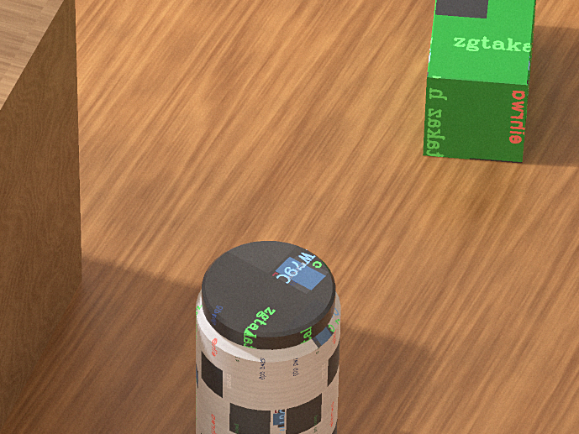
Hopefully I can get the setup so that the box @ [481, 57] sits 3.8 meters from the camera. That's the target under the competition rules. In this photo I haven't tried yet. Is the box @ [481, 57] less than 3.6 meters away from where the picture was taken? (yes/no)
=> Yes
